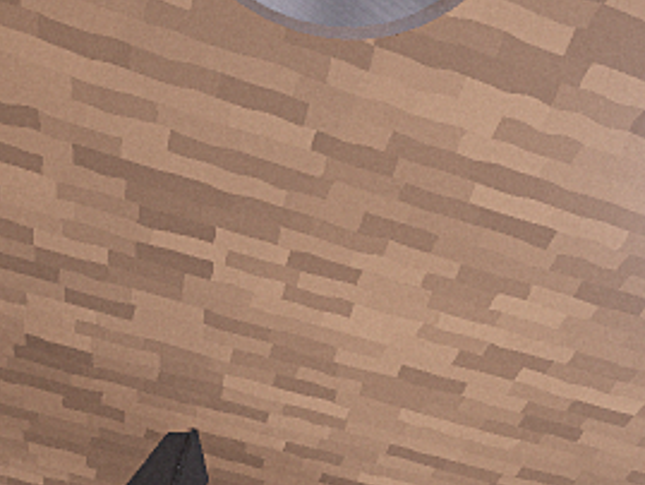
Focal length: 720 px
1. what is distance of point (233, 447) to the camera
about 408 mm
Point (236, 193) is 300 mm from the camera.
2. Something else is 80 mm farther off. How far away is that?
380 mm
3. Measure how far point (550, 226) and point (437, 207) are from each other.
about 47 mm
